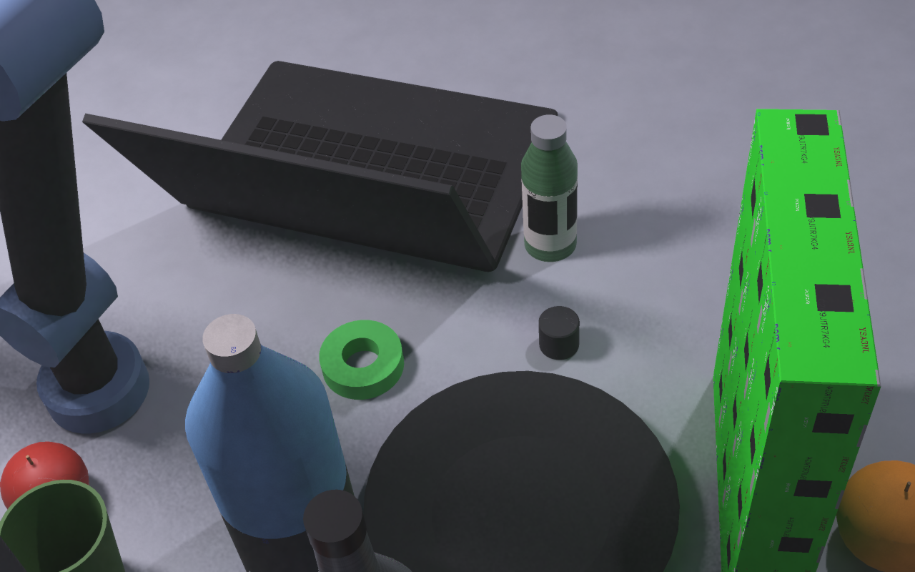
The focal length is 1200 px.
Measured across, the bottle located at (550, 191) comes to 5 cm.
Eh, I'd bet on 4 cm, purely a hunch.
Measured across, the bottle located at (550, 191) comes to 5 cm.
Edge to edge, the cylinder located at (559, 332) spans 3 cm.
